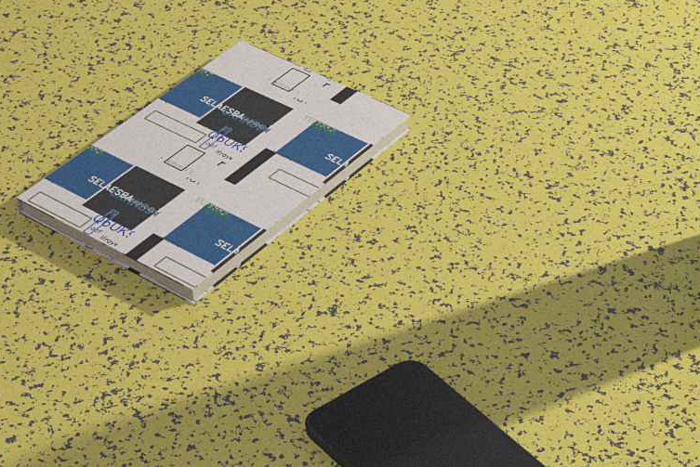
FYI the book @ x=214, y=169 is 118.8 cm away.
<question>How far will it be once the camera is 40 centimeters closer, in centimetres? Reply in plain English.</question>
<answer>Going by the figure you gave, it's 78.8 centimeters.</answer>
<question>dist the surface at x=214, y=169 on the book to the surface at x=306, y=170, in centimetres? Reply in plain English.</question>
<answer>5.5 centimeters</answer>
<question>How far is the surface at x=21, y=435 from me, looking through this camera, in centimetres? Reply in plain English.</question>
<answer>103.8 centimeters.</answer>
